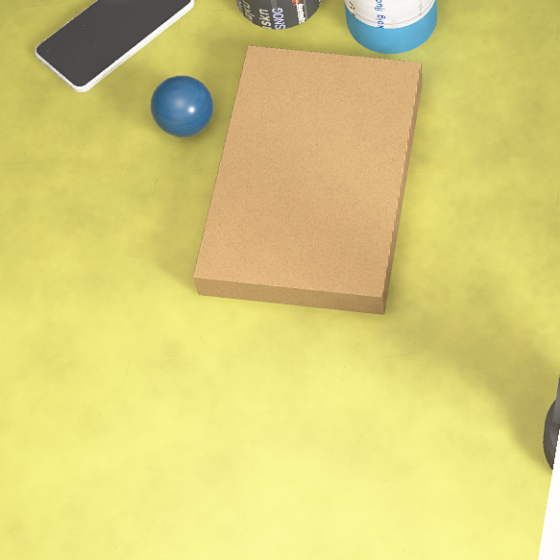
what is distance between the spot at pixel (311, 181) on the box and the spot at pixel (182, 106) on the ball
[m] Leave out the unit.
0.14

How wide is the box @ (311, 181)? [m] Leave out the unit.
0.17

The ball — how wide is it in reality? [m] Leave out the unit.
0.05

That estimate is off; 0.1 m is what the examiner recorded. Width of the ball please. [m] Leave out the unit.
0.1

